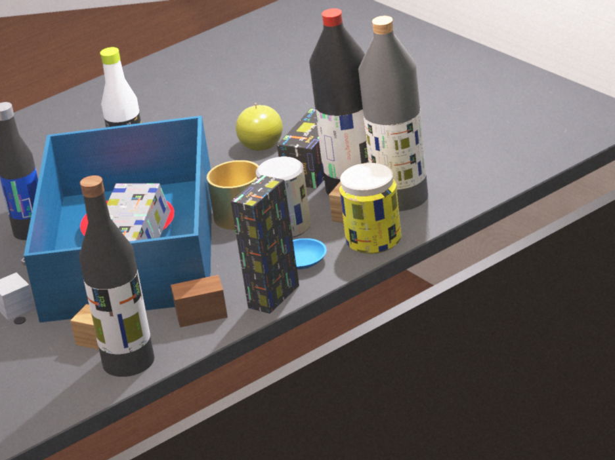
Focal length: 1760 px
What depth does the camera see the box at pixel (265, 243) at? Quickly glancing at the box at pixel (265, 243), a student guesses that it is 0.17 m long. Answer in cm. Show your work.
True size ≈ 19.7 cm
Opposite edges: (256, 180), (274, 309)
Size in the image = √((274 − 256)² + (309 − 180)²) = 130 px
Depth = focal length × true size ÷ size in the image = 1760 × 19.7 ÷ 130 = 266.7 cm
